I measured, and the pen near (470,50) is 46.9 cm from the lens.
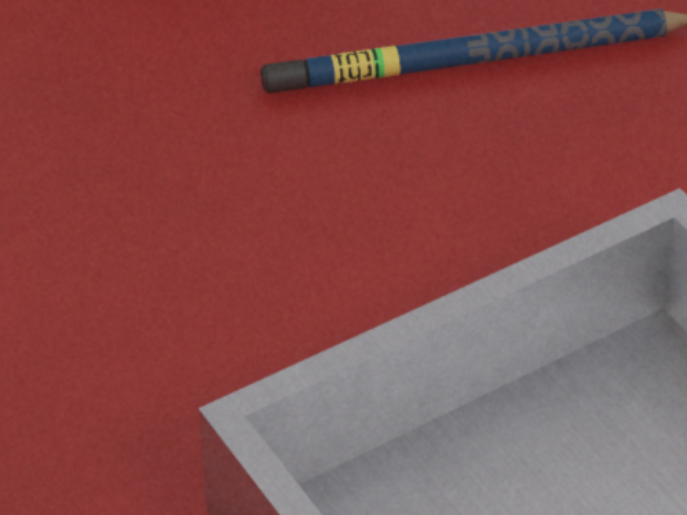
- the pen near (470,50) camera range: 46.9 cm
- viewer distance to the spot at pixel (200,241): 43.6 cm
